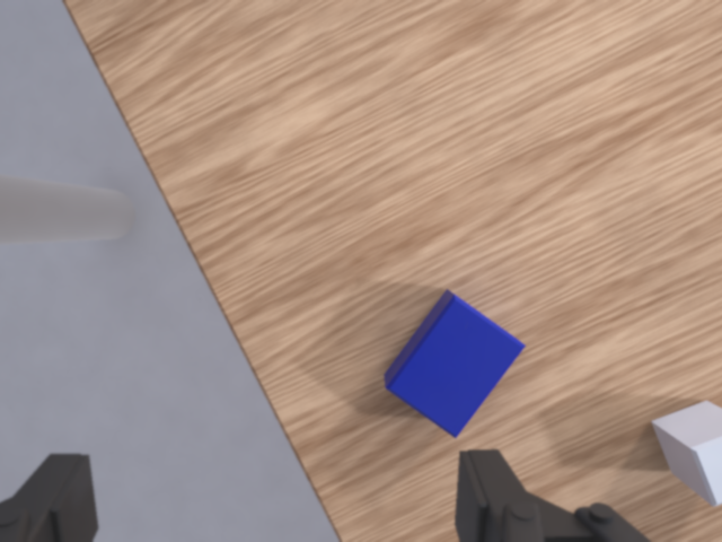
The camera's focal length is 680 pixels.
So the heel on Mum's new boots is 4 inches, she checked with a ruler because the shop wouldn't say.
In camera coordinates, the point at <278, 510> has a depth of 49 inches.
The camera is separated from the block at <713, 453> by 10 inches.
